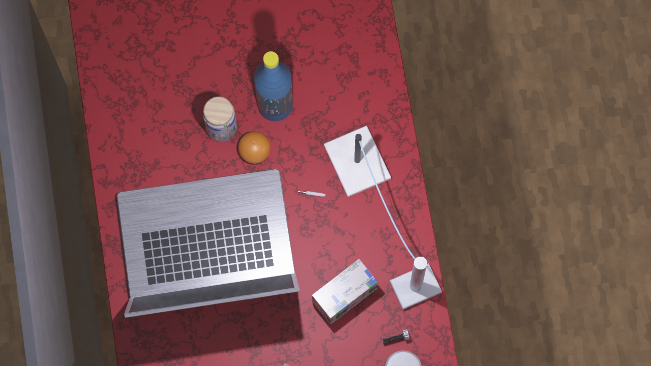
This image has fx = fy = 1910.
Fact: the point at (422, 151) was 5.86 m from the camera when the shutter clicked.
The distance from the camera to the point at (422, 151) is 5.86 m.
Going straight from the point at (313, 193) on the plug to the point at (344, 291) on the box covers 0.29 m.
